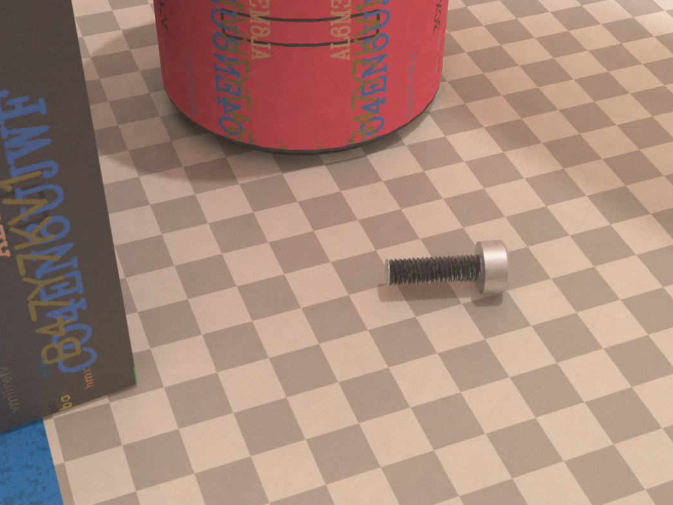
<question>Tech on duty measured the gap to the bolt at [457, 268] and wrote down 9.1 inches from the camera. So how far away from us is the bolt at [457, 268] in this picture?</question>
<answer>9.1 inches</answer>
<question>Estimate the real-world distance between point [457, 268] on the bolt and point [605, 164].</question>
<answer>around 2.4 inches</answer>
